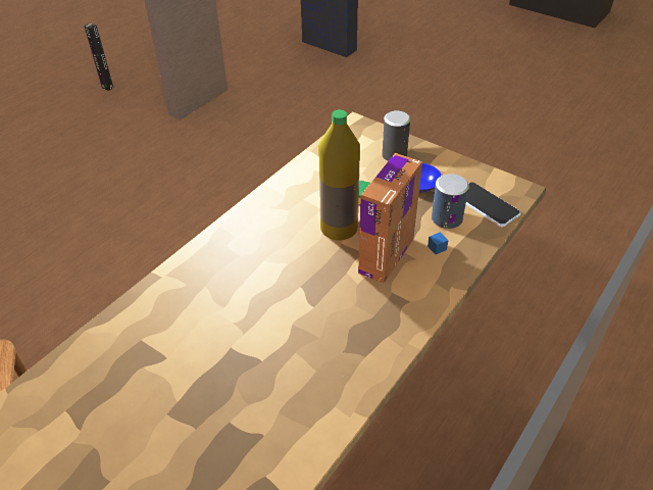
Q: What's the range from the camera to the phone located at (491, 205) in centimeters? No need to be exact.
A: approximately 155cm
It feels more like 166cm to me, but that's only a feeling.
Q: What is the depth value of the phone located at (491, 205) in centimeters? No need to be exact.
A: approximately 155cm
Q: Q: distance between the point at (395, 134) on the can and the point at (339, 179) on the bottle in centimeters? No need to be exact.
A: approximately 33cm
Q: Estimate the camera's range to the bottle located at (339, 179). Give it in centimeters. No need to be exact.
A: approximately 136cm
